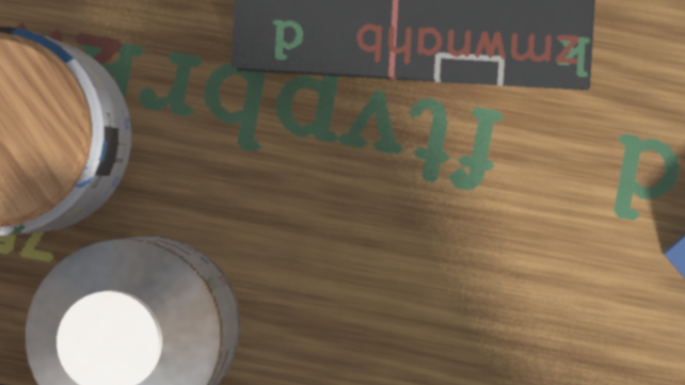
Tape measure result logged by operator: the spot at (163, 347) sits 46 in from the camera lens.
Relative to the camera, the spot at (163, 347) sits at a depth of 46 in.
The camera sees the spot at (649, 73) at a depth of 51 in.
